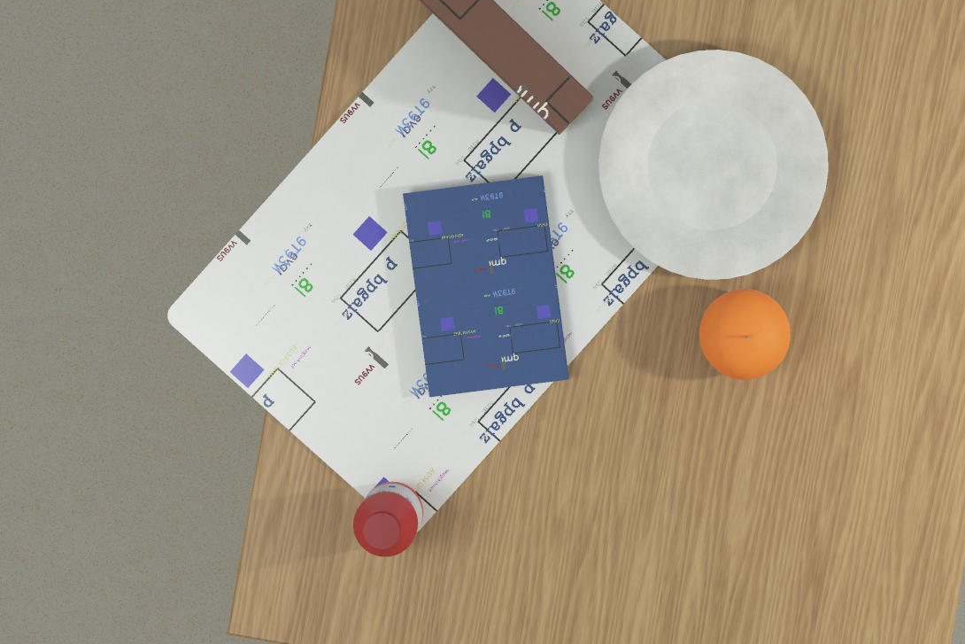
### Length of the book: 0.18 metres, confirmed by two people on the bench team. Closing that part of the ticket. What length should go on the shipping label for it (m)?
0.18 metres

